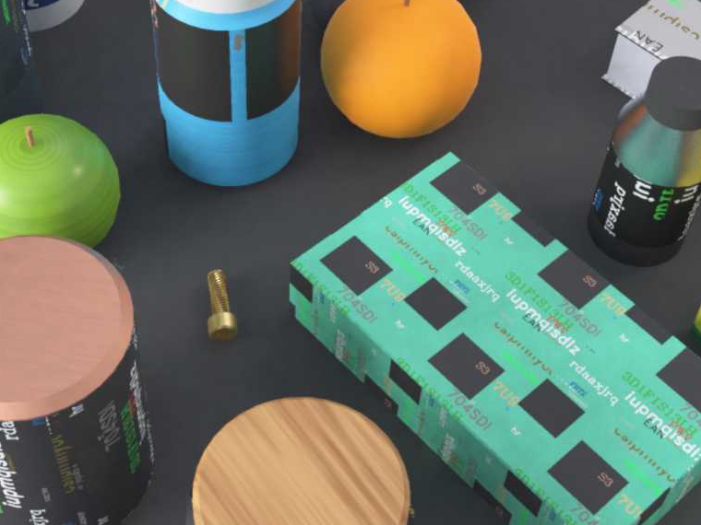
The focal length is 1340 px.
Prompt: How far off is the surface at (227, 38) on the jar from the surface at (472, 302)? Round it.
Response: ~15 centimeters.

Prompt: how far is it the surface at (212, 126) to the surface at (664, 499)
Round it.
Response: ~24 centimeters.

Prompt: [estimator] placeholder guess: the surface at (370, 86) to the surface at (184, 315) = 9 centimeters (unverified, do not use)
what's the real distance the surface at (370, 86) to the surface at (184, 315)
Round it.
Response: ~13 centimeters.

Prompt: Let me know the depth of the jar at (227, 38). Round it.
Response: ~54 centimeters.

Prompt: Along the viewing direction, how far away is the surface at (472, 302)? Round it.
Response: ~55 centimeters.

